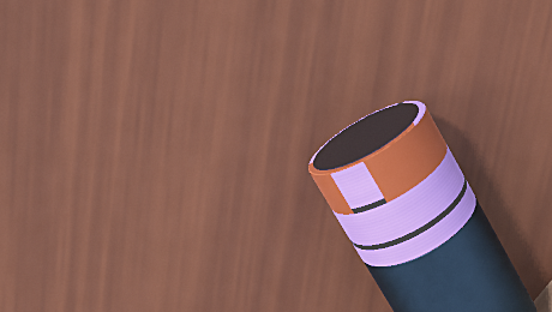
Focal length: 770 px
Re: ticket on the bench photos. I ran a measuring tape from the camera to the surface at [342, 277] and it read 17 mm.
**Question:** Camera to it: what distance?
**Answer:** About 17.4 centimeters, going by the photo. Is 17 mm a typo?

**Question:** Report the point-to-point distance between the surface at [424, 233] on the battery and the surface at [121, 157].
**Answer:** 6.6 centimeters

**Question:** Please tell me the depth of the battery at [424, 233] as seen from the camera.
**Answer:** 14.2 centimeters

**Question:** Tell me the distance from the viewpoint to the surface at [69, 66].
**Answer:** 16.1 centimeters

